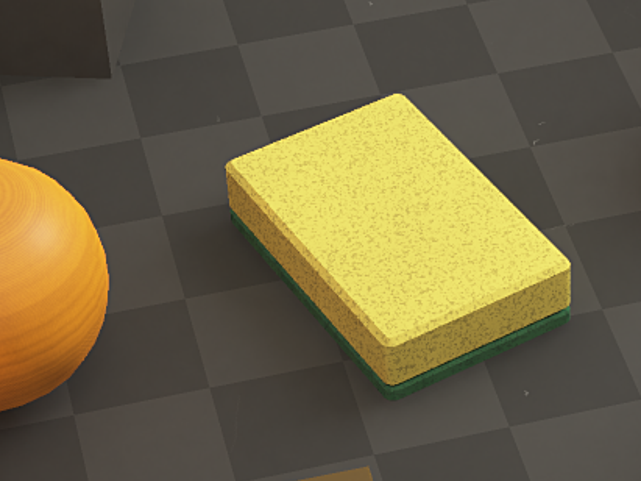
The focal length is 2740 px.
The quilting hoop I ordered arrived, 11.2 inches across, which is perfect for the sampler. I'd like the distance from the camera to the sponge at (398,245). 34.5 inches
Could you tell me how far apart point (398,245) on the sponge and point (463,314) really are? 1.5 inches
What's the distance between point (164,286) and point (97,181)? 2.4 inches
